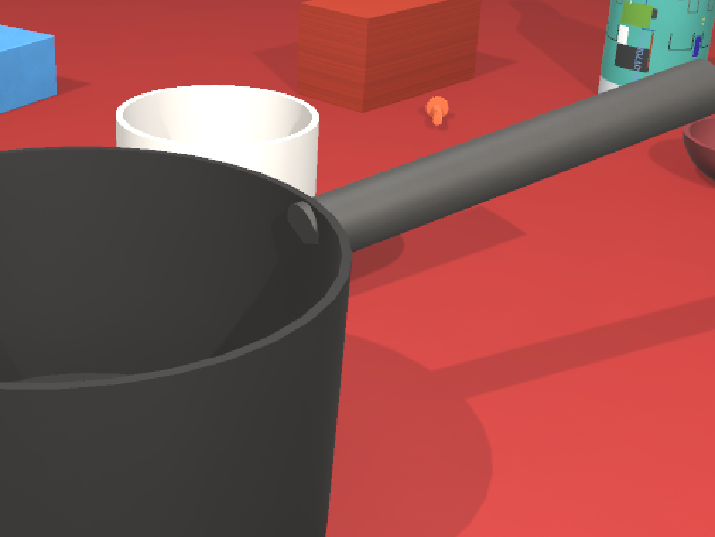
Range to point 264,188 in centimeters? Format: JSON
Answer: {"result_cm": 40.2}
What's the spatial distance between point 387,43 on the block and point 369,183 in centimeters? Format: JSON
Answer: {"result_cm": 41.1}
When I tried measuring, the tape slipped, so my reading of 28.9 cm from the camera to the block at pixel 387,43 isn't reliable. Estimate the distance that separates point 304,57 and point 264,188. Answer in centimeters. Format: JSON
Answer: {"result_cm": 42.1}
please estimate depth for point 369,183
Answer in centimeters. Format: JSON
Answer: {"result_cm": 39.4}
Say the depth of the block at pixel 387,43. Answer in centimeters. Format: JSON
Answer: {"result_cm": 78.6}
